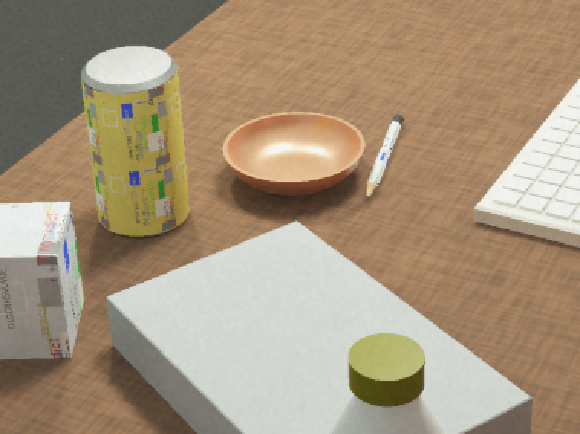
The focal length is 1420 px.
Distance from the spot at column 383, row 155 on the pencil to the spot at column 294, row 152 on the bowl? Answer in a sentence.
I get 2.7 inches.
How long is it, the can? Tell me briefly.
Estimated 5.2 inches.
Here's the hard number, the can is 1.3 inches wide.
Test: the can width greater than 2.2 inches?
no
